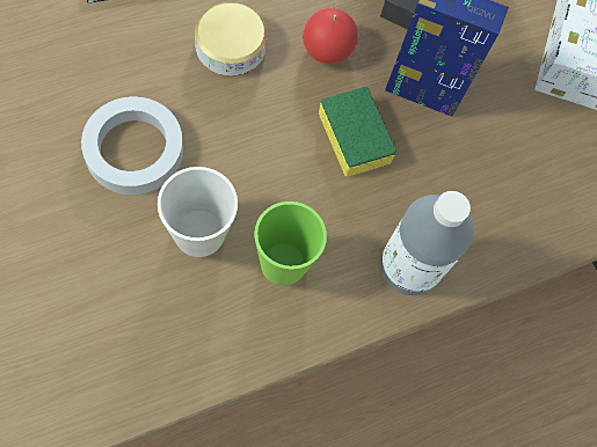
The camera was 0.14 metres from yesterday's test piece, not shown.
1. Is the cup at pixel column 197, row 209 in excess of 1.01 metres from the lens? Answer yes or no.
No.
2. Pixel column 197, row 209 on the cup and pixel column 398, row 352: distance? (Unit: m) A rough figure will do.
0.76 metres.
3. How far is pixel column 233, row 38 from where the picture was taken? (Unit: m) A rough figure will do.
0.92 metres.
